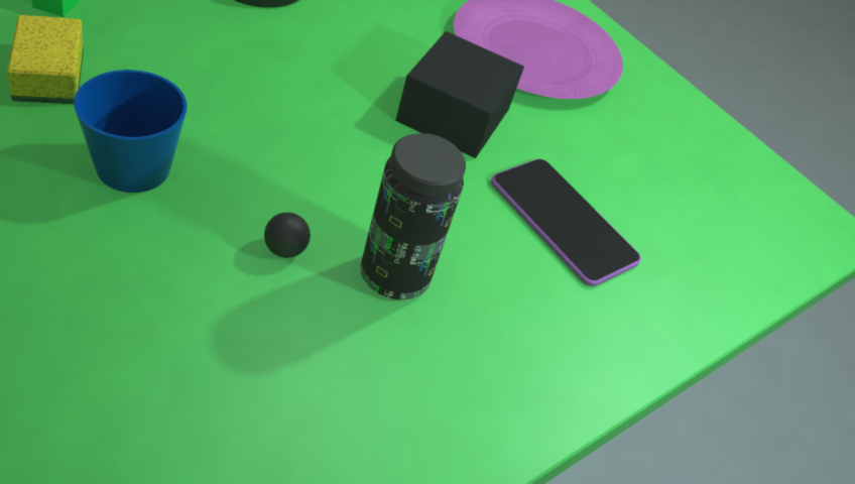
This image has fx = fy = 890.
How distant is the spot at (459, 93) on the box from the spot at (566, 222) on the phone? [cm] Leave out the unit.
16.7
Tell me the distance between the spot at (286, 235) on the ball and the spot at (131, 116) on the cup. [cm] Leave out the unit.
19.6
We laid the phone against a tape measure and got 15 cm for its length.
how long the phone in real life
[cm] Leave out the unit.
15
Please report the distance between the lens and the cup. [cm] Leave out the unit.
78.5
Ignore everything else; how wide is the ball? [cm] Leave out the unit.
3.7
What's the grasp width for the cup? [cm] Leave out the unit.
8.4
